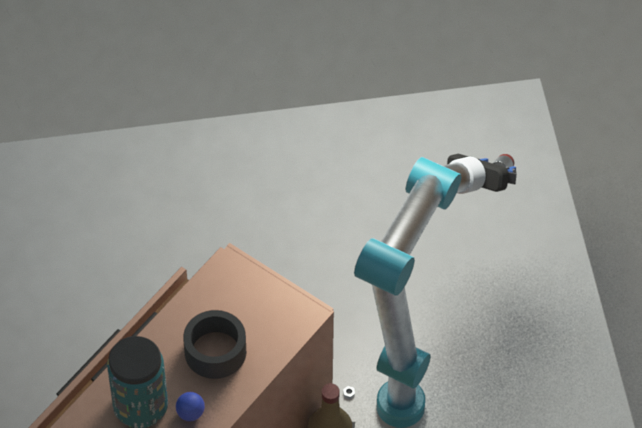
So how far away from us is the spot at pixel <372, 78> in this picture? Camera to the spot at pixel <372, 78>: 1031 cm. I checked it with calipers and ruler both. The camera is 1031 cm from the spot at pixel <372, 78>.
